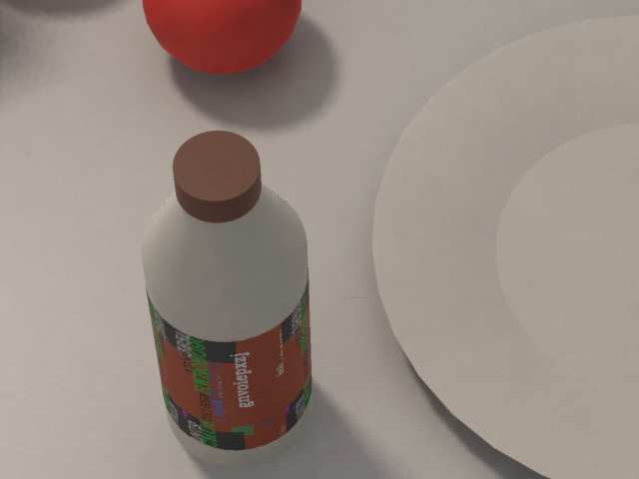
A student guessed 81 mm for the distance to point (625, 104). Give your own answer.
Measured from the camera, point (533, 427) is 771 mm away.
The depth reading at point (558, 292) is 817 mm.
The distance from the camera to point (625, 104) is 870 mm.
